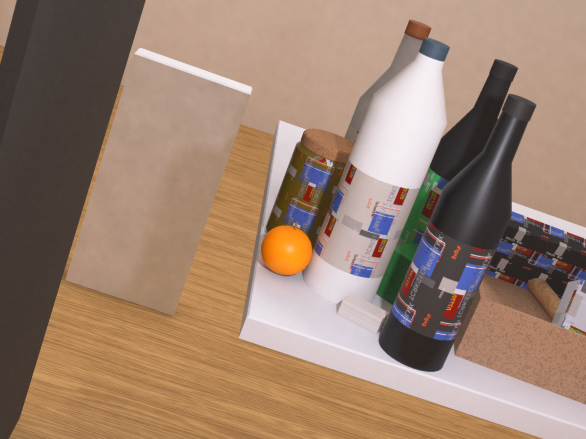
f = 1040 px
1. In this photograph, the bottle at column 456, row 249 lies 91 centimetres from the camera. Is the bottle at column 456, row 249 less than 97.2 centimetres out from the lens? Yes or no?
yes
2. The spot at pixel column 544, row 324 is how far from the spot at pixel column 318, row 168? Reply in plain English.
From the spot at pixel column 318, row 168 to the spot at pixel column 544, row 324 it is 27.6 centimetres.
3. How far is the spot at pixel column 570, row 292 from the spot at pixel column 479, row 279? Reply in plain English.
Measured point to point, the spot at pixel column 570, row 292 and the spot at pixel column 479, row 279 are 16.4 centimetres apart.
